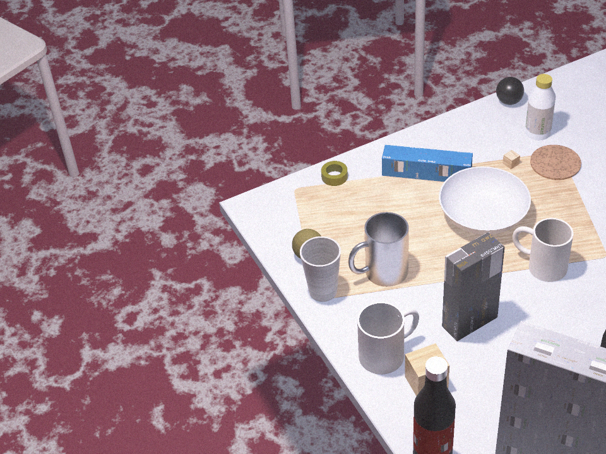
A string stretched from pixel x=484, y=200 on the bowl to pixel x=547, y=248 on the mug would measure 0.2 m.
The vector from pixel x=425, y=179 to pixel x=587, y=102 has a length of 0.4 m.
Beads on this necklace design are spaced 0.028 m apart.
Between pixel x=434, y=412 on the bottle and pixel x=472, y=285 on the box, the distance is 0.3 m.
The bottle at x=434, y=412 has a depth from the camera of 1.6 m.
